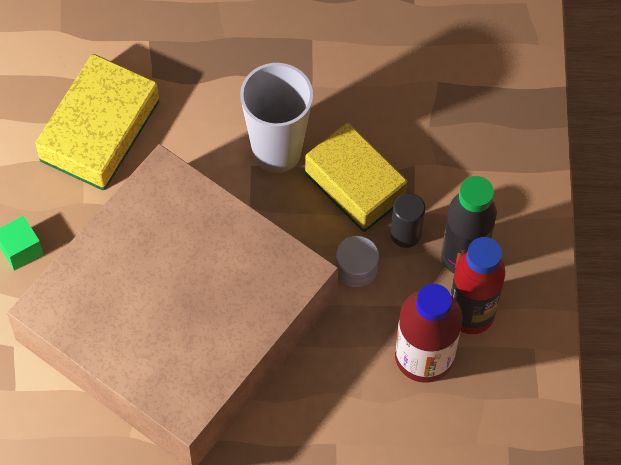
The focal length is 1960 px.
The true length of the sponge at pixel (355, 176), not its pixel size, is 0.09 meters.
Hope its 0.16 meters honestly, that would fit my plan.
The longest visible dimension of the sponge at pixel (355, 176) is 0.09 meters.
